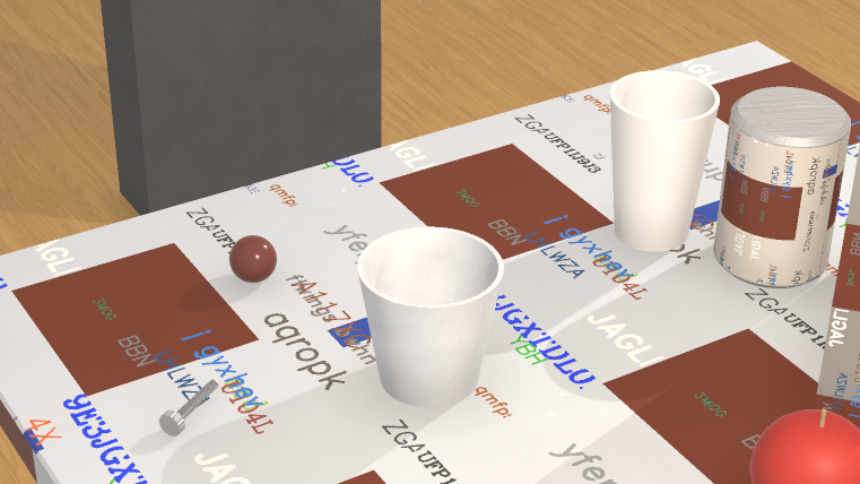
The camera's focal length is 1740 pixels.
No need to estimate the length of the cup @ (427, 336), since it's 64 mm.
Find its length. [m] It's 0.064 meters long.
